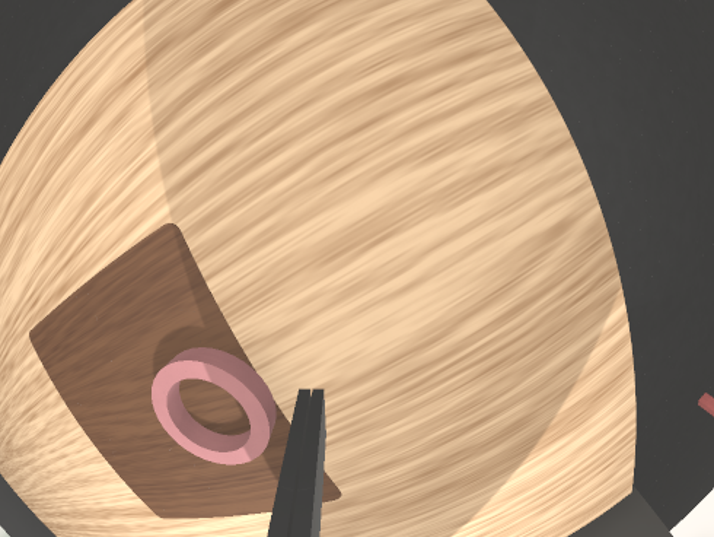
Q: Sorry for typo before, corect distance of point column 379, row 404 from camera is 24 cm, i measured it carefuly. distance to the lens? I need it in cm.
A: 24 cm
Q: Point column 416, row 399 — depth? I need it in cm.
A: 23.9 cm
